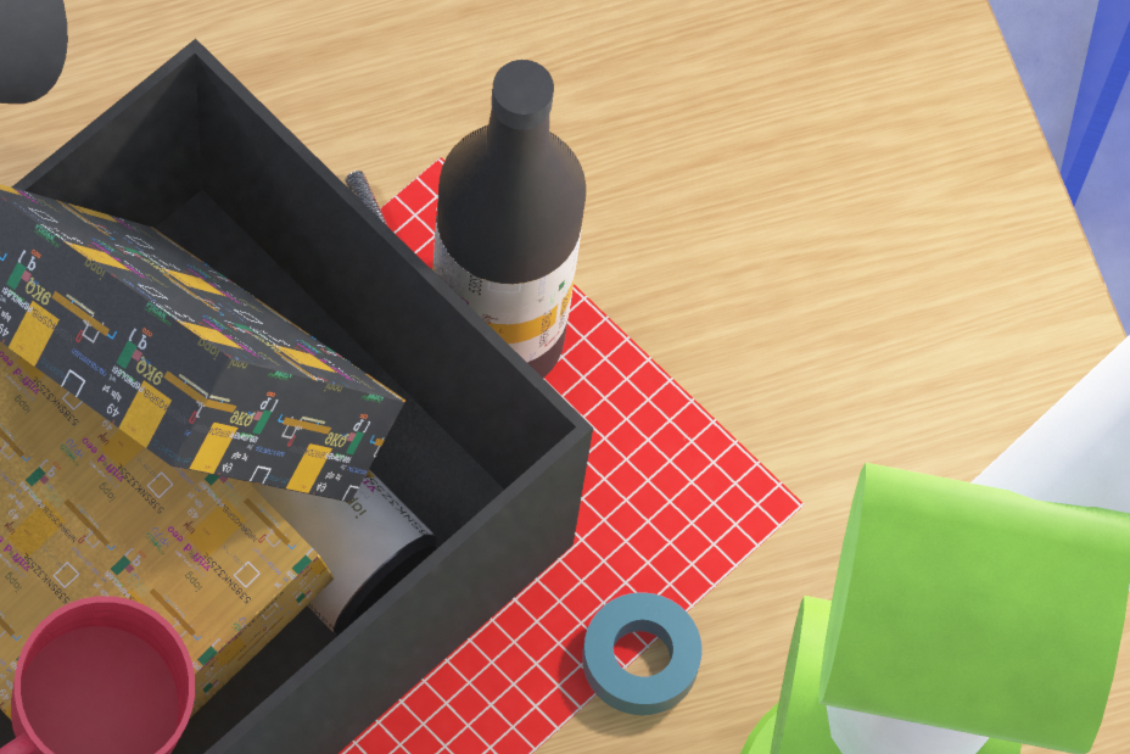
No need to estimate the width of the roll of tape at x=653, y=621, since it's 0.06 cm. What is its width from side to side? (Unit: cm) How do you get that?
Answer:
0.06 cm can't be right, so I'll go by the picture.
Depth ≈ 214.7 cm
Endpoints: (584, 639), (698, 667)
Size in the image = √((698 − 584)² + (667 − 639)²) = 117 px
Focal length ≈ 4040 px
Physical size = depth × size in the image ÷ focal length = 214.7 × 117 ÷ 4040 = 6.2 cm
